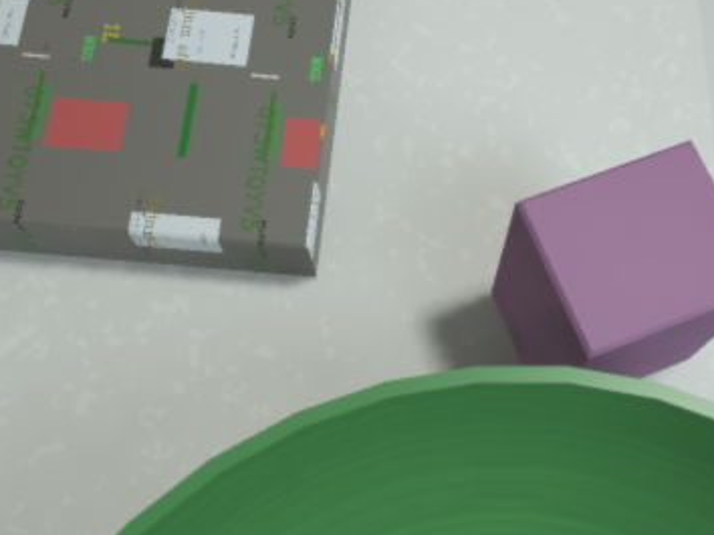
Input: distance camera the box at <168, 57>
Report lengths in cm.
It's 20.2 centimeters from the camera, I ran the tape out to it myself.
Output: 20.2
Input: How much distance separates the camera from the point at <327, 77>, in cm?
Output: 19.9
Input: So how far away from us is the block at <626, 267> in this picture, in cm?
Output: 14.8
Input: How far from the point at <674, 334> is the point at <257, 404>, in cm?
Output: 8.7
